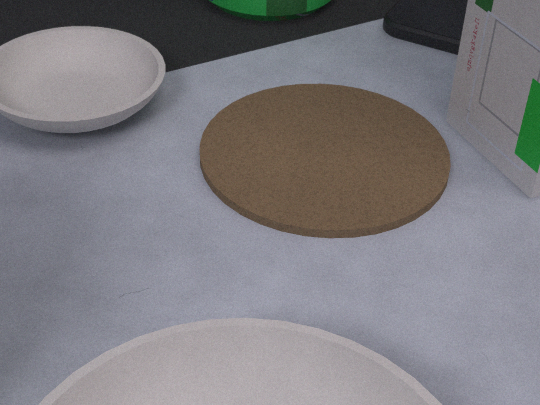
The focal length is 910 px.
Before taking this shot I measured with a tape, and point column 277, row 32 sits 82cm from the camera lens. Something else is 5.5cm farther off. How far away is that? 87.5cm
